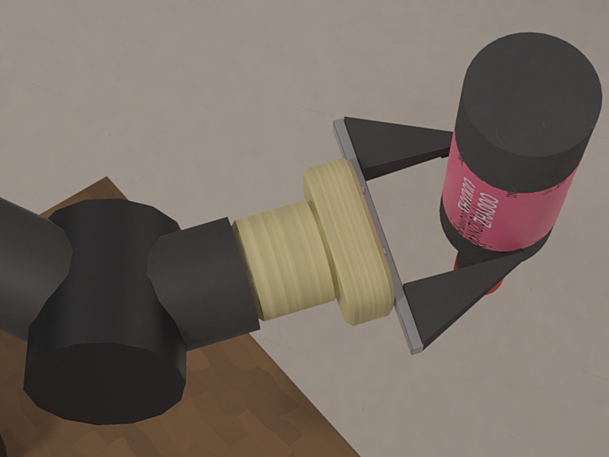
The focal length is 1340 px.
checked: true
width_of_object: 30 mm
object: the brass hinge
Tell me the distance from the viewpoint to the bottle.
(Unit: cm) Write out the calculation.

Physical size ≈ 5.8 cm
Opposite edges: (452, 142), (578, 167)
Apparent size = √((578 - 452)² + (167 - 142)²) = 128 px
Depth = focal length × physical size / apparent size = 1340 × 5.8 / 128 = 60.7 cm
